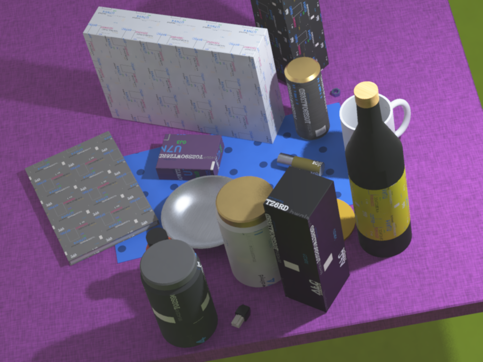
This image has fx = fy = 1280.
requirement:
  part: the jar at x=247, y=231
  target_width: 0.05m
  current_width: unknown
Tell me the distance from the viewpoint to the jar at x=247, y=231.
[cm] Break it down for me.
Real size: about 6.8 cm
Endpoints: (221, 234), (269, 230)
Apparent size = sqrt((269 - 221)^2 + (234 - 230)^2) = 48 px
Depth = focal length * real size / apparent size = 1280 * 6.8 / 48 = 181.3 cm
